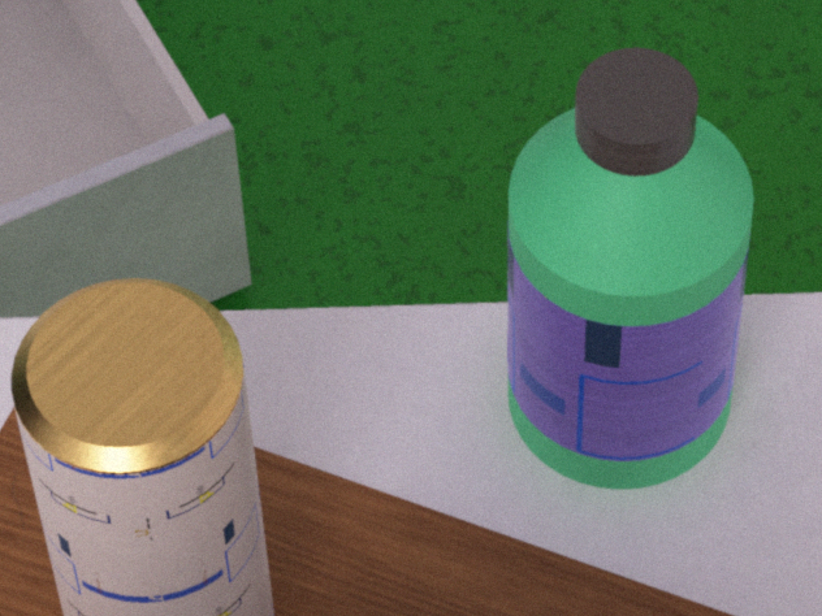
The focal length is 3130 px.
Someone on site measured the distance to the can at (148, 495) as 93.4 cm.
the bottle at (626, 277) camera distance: 101.9 cm
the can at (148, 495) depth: 93.4 cm
